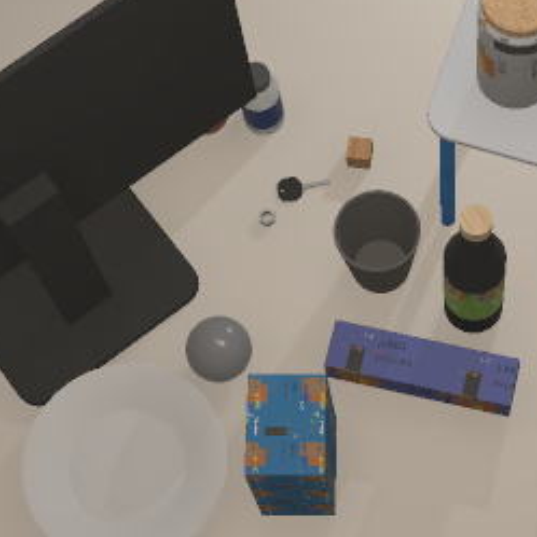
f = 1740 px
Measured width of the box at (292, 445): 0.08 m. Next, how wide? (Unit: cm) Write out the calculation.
Real span ≈ 8.0 cm (given)
So the width is 8.0 cm.
